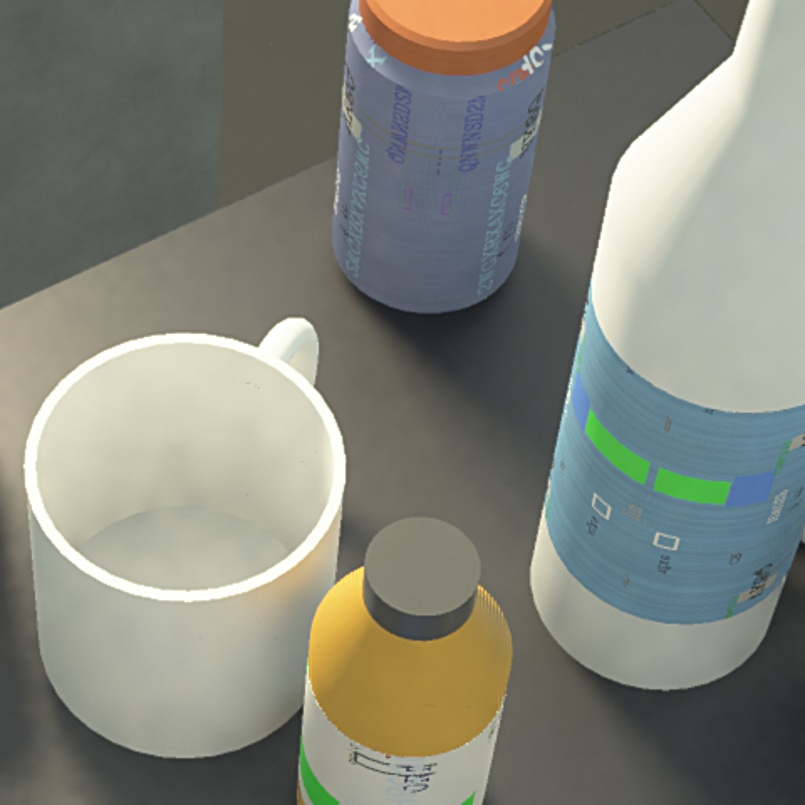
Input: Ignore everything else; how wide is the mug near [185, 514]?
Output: roughly 8.8 cm
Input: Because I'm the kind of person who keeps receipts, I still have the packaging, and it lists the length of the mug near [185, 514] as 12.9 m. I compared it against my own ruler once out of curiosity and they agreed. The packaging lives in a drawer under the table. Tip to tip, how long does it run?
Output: I think there's been a mix-up: it looks like 12.9 cm, not 12.9 m.
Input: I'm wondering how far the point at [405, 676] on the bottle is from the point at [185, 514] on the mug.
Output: roughly 16.8 cm
